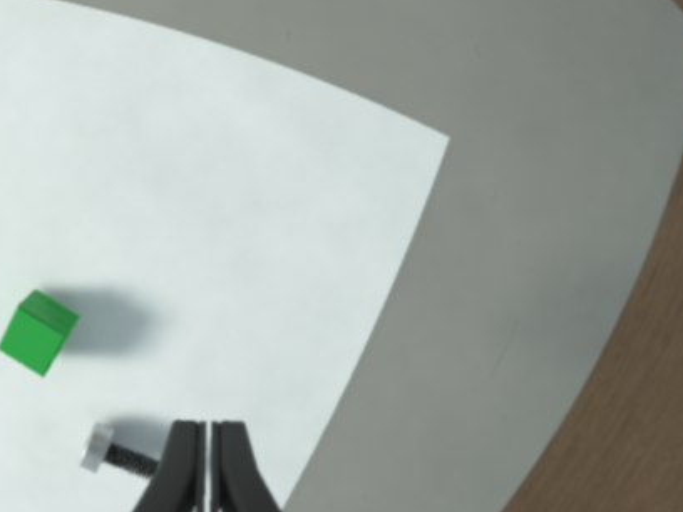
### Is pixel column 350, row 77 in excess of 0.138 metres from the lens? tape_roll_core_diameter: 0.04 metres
Yep

